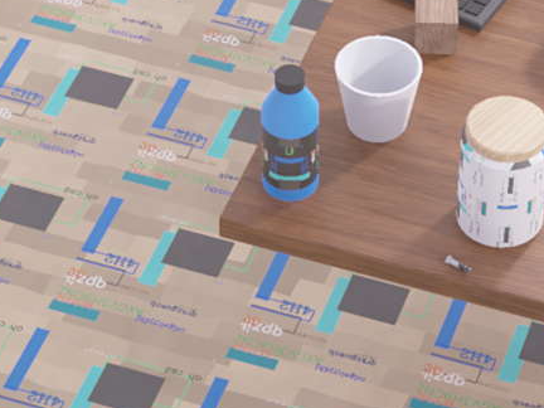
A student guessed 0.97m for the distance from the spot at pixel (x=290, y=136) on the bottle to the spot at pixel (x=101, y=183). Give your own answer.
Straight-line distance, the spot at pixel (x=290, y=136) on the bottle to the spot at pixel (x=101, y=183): 1.06m.
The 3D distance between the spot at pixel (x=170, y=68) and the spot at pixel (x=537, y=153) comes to 1.32m.
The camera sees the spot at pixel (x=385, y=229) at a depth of 2.48m.
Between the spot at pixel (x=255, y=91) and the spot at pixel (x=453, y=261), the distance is 1.19m.
